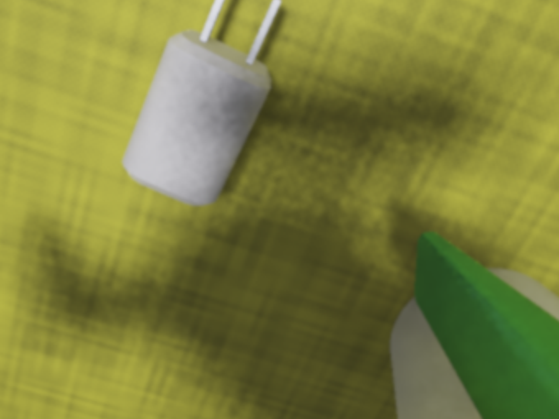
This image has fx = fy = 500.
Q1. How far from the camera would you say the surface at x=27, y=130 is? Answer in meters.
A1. 0.15

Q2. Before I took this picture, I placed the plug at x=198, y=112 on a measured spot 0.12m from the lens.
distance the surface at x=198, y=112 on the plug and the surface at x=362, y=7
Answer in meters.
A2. 0.05

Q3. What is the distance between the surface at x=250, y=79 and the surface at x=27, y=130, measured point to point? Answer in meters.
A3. 0.08

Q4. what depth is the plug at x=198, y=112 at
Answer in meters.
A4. 0.12

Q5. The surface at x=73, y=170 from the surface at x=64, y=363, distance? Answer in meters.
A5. 0.08

